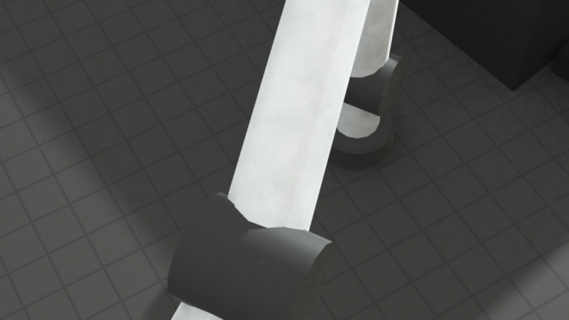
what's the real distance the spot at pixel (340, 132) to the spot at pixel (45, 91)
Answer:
About 331 millimetres apart.
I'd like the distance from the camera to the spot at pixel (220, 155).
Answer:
991 millimetres, roughly.
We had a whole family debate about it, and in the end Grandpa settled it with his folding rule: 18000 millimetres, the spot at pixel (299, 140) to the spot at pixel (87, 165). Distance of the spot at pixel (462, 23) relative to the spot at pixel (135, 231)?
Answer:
About 417 millimetres apart.
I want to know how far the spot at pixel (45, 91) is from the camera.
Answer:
About 1039 millimetres from the camera.
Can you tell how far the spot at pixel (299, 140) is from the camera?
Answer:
It's roughly 493 millimetres from the lens.
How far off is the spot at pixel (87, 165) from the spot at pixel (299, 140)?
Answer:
18000 millimetres can't be right. It looks like about 538 millimetres.
